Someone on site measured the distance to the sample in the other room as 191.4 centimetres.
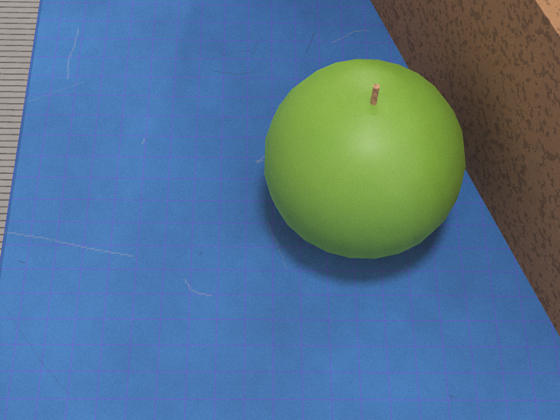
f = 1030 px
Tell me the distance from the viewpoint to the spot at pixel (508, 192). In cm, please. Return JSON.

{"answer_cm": 44.1}

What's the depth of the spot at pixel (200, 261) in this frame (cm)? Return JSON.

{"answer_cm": 44.9}

